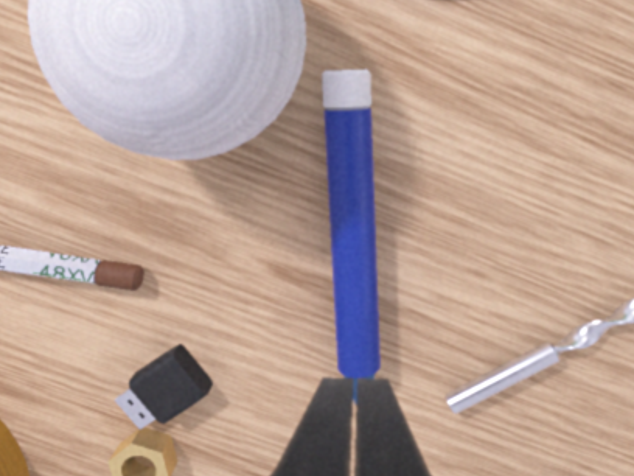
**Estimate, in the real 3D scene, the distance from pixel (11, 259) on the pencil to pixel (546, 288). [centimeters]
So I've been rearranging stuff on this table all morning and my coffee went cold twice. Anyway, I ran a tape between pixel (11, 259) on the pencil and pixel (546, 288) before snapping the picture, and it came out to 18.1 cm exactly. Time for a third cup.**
18.1 centimeters

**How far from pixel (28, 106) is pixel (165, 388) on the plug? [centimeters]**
10.4 centimeters

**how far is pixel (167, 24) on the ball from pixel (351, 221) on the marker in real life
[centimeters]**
8.4 centimeters

